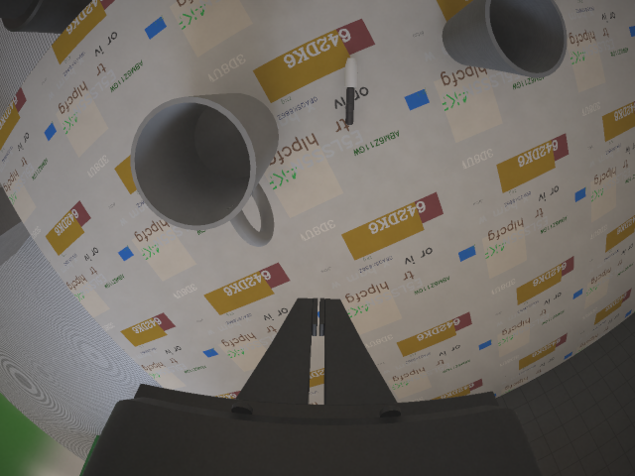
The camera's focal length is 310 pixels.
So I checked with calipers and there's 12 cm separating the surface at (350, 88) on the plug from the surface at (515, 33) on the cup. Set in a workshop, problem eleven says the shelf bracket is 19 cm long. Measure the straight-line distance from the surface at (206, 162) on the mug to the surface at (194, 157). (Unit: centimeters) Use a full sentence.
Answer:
The vector from the surface at (206, 162) on the mug to the surface at (194, 157) has a length of 1.1 cm.
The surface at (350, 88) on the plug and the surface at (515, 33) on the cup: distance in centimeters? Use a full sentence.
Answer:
The Euclidean distance from the surface at (350, 88) on the plug to the surface at (515, 33) on the cup measures 12 cm.
